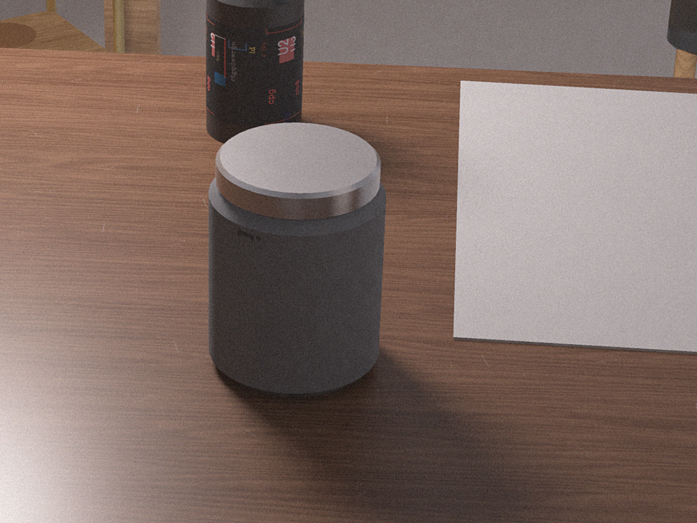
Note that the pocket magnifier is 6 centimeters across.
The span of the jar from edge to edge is 9 centimeters.
